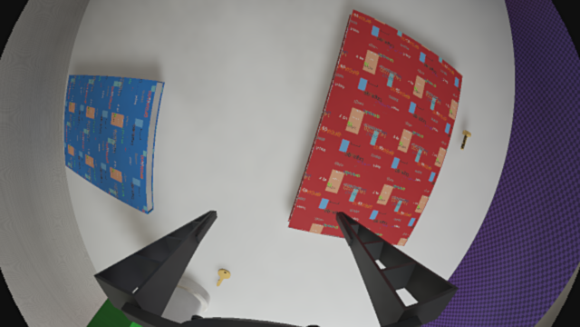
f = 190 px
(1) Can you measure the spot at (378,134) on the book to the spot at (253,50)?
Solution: 6.1 inches
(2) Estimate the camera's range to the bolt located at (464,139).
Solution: 7.4 inches
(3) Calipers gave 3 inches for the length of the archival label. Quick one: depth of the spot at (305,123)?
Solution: 7.5 inches
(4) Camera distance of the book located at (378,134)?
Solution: 7.1 inches
